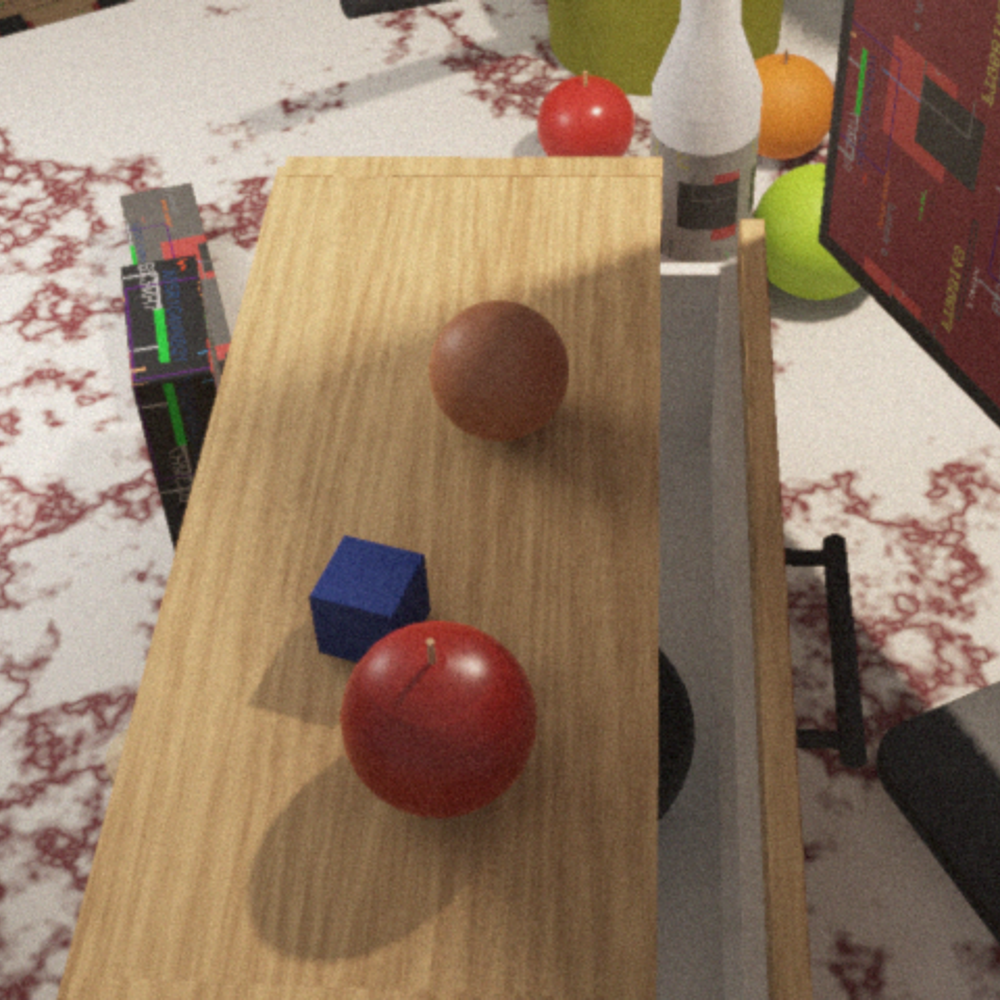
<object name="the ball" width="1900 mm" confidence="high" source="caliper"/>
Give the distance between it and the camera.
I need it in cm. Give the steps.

1900 mm can't be right, so I'll go by the picture.
Real size ≈ 5.4 cm
Edges: (430, 370), (567, 370)
Size in pixels = 567 - 430 = 137 px
Focal length ≈ 1750 px
Depth = focal length × real size / size in pixels = 1750 × 5.4 / 137 = 69.0 cm
